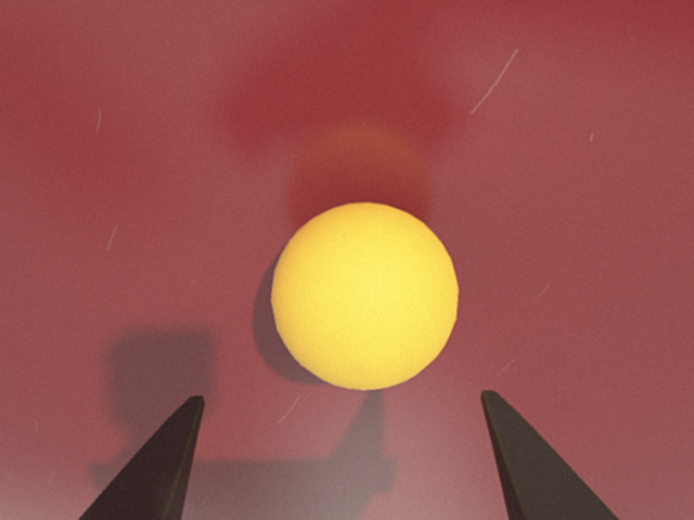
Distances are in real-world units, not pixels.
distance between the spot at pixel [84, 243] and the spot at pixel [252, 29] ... 9 centimeters
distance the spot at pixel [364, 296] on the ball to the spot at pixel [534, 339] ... 11 centimeters
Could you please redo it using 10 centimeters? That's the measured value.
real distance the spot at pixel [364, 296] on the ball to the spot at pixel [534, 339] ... 10 centimeters
